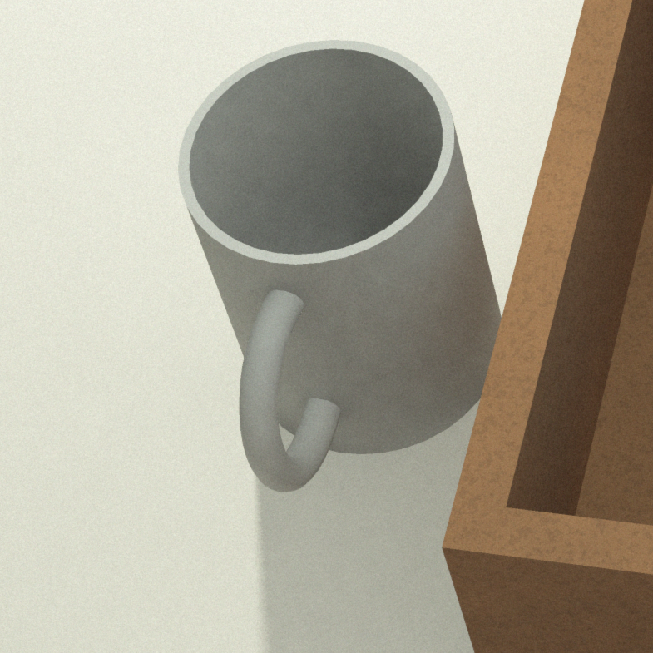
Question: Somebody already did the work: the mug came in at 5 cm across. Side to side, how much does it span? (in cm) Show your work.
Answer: Physical size = 5.0 cm (your figure)
Answer: 5.0 cm
